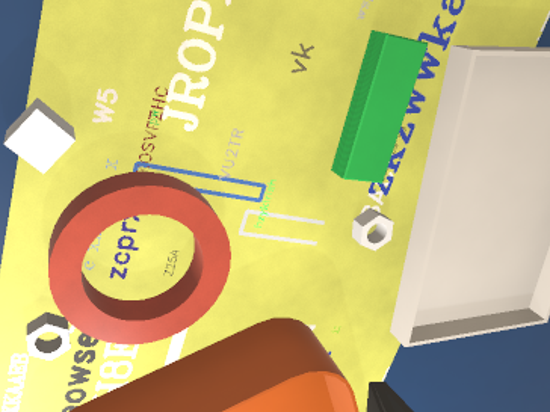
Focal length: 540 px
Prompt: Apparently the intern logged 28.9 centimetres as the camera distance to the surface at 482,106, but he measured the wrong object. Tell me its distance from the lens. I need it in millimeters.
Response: 404

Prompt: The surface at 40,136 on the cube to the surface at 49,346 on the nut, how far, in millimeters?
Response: 151

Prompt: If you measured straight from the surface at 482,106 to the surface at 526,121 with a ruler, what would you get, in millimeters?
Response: 46

